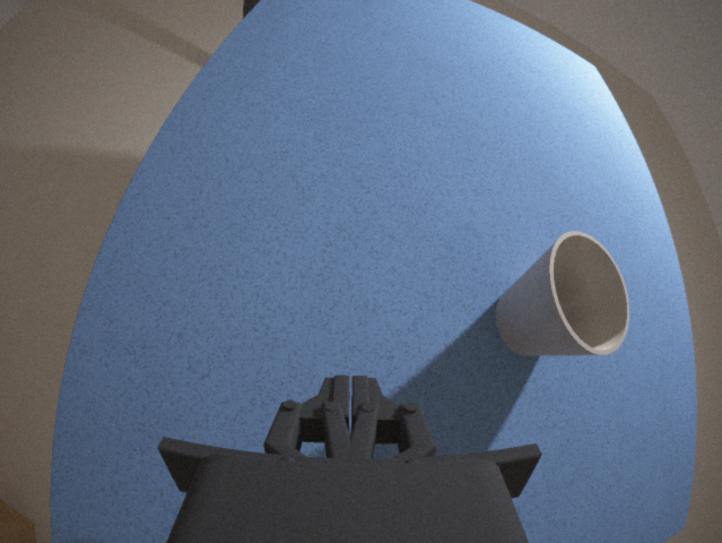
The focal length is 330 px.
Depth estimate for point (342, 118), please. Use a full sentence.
The distance between the lens and point (342, 118) is 28.1cm.
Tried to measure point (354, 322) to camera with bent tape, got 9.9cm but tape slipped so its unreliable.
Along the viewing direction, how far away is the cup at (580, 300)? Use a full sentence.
The cup at (580, 300) has a depth from the camera of 22cm.
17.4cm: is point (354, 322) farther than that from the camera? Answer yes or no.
yes
